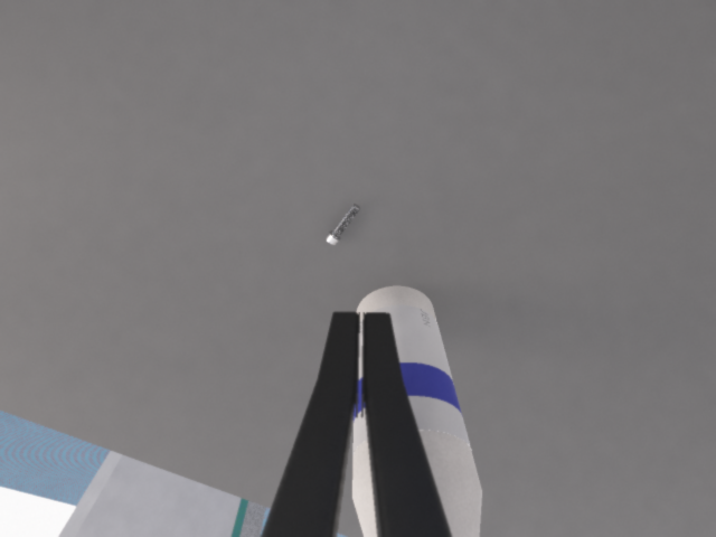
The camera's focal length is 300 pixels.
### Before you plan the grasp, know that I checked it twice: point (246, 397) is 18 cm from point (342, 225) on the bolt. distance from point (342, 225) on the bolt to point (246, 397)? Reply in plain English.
You said it's 18 cm.

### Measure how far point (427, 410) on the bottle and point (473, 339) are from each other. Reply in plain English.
9.7 cm

